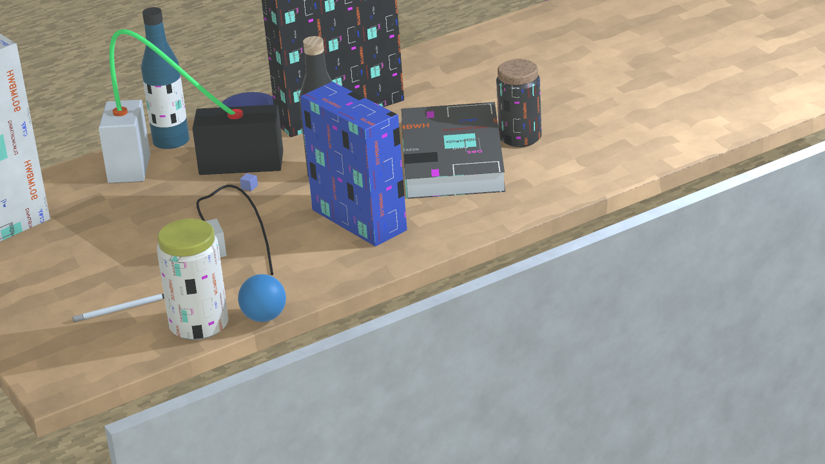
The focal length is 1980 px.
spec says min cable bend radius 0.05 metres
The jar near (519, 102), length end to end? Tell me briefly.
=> Roughly 0.14 metres at its longest.
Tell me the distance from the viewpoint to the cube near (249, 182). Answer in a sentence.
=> The depth is 3.06 metres.
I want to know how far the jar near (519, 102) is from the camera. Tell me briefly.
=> Maybe 3.08 metres.
